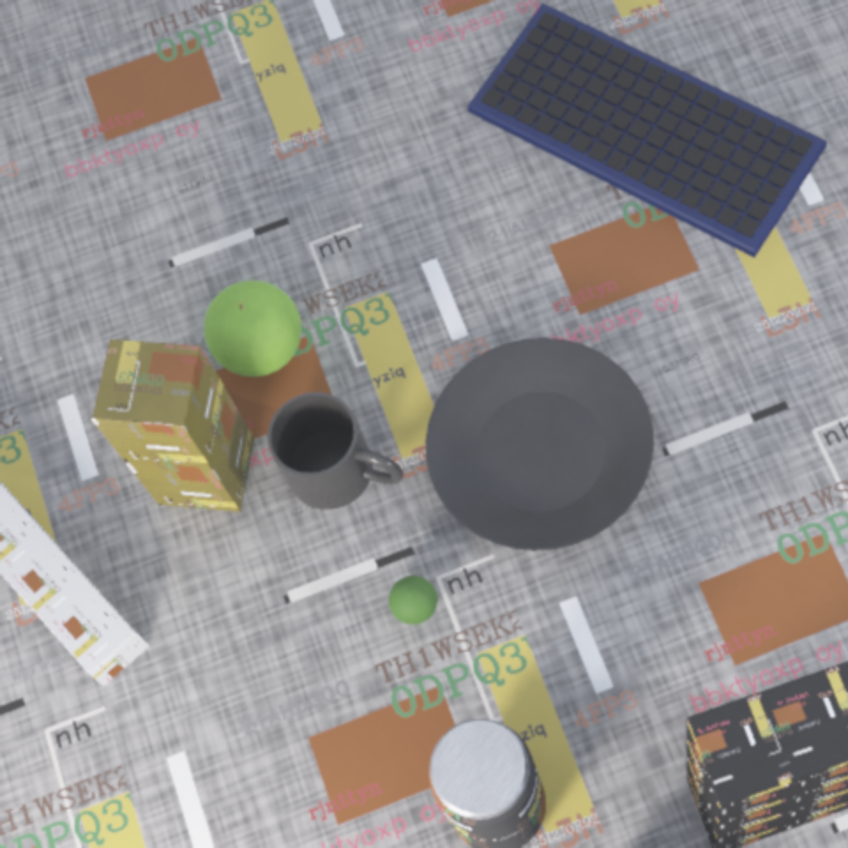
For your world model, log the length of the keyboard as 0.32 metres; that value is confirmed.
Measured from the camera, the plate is 1.64 metres away.
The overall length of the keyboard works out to 0.32 metres.
